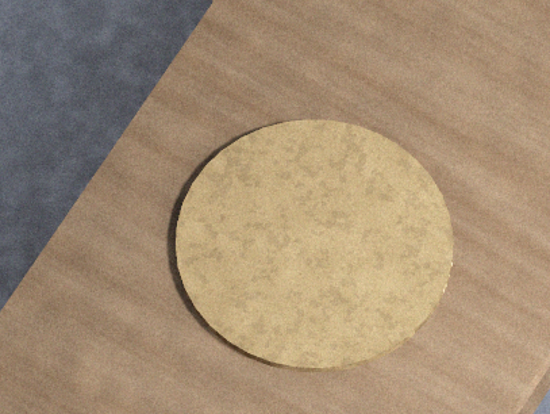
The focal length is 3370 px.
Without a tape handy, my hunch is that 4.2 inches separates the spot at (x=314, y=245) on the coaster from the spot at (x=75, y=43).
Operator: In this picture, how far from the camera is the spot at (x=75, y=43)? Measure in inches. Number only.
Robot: 44.2
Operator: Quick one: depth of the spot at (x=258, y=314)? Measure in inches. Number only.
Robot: 46.5
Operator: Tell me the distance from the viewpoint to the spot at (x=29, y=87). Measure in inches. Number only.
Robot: 43.3
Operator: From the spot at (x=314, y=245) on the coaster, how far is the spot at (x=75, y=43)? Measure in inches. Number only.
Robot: 5
